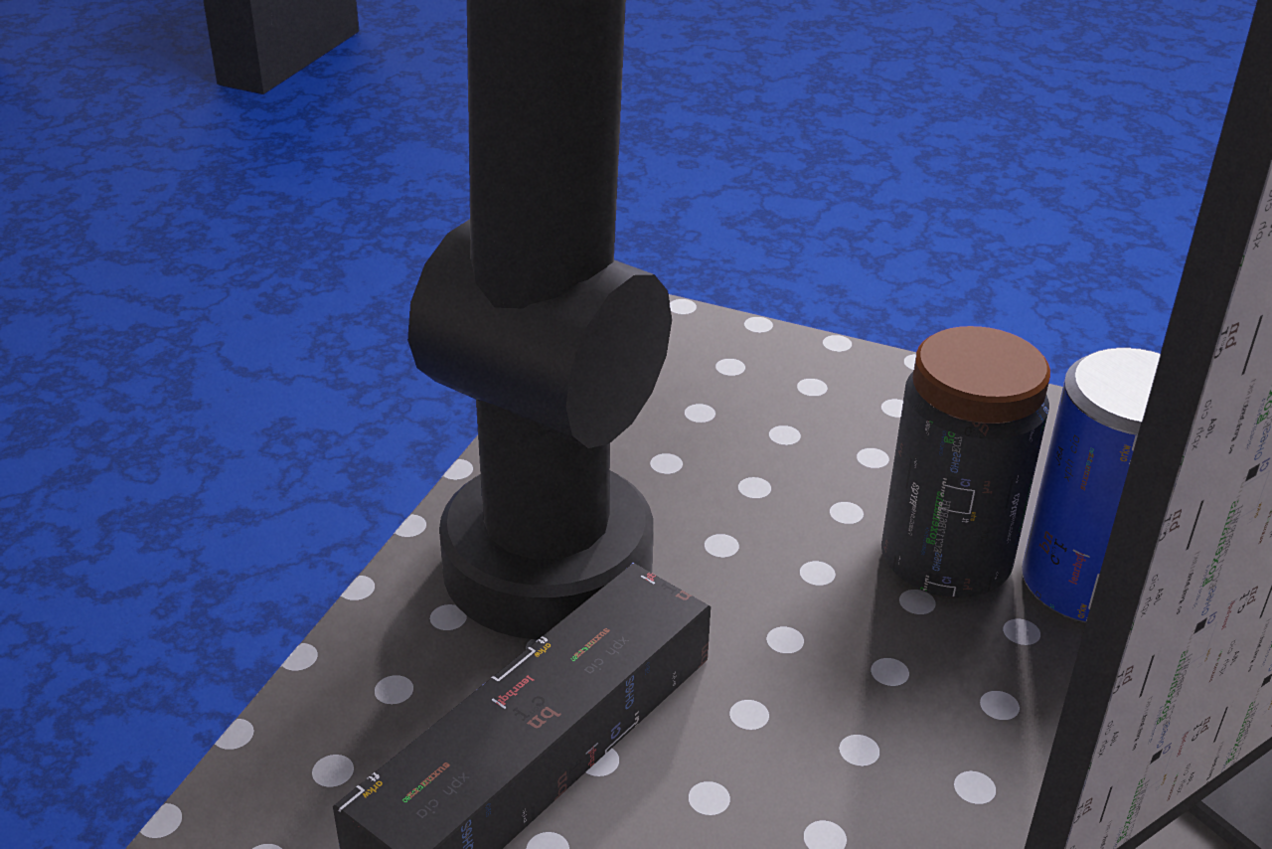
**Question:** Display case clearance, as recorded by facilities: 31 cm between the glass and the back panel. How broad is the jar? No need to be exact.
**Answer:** 6 cm

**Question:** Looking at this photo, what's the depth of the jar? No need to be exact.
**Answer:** 67 cm

